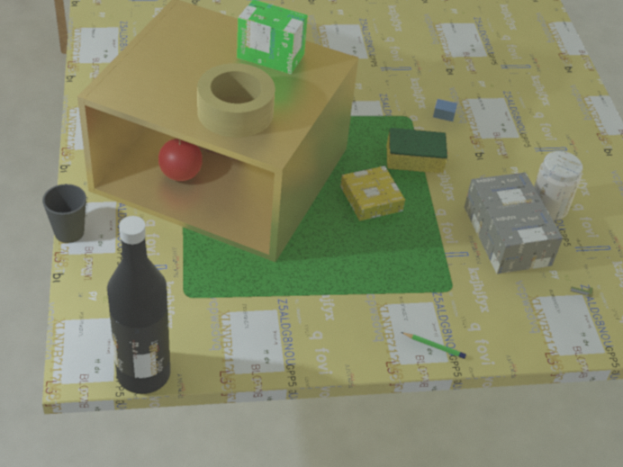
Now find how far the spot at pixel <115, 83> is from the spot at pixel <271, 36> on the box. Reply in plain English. From the spot at pixel <271, 36> on the box to the spot at pixel <115, 83> it is 0.25 m.
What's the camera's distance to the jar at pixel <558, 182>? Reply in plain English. Along the camera's viewing axis, the jar at pixel <558, 182> is 1.61 m out.
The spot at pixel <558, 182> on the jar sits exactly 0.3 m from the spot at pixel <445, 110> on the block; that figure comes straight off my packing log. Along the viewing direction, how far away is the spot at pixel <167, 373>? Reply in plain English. Relative to the camera, the spot at pixel <167, 373> sits at a depth of 1.42 m.
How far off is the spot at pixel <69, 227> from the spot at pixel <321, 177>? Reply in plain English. From the spot at pixel <321, 177> to the spot at pixel <69, 227> it is 0.43 m.
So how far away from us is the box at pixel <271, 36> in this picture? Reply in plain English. The box at pixel <271, 36> is at a depth of 1.56 m.
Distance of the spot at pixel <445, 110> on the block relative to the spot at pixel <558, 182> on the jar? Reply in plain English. Measured in 3D, the distance from the spot at pixel <558, 182> on the jar to the spot at pixel <445, 110> on the block is 0.3 m.
